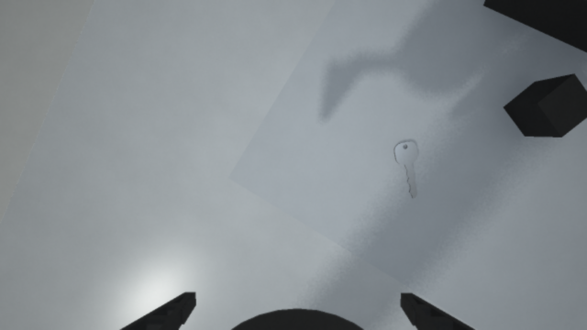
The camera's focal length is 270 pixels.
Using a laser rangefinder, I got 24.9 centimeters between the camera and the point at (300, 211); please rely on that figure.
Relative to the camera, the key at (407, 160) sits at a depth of 24.1 centimeters.
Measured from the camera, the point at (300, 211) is 24.9 centimeters away.
